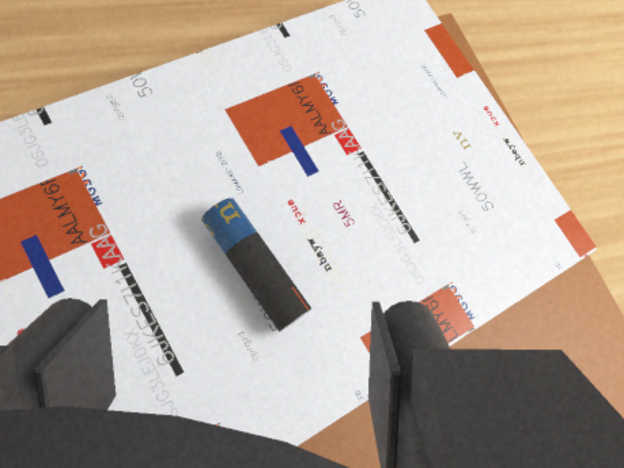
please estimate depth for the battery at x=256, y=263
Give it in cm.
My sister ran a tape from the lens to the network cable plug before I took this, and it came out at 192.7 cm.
20.2 cm

